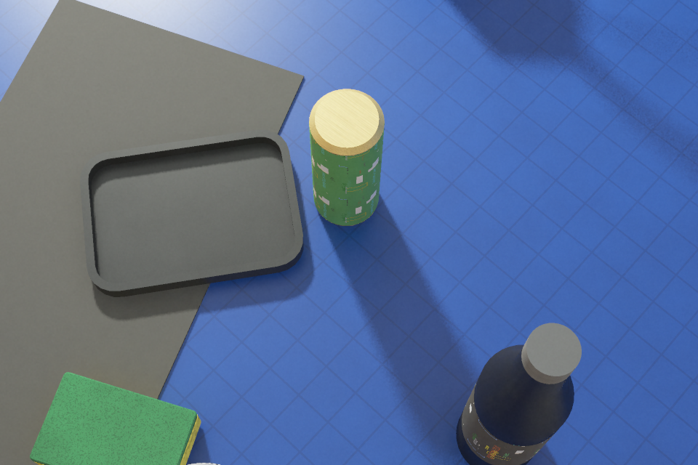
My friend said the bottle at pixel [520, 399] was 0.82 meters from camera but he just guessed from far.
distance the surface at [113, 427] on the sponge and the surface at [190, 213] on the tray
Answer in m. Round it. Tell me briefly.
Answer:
Around 0.19 meters, point to point.
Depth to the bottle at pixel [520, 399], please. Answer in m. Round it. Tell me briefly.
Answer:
Its depth is about 0.62 meters.
